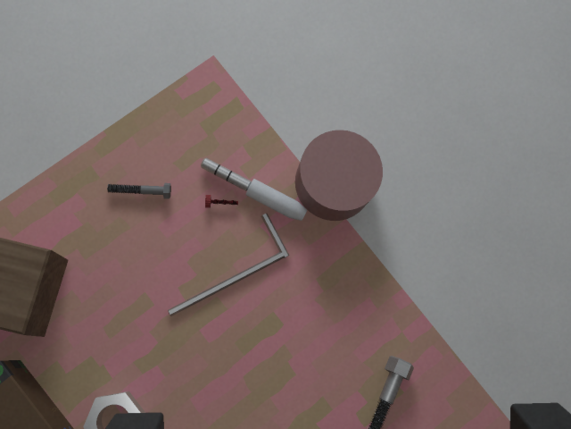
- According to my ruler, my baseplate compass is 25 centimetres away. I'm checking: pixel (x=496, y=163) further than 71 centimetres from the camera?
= no
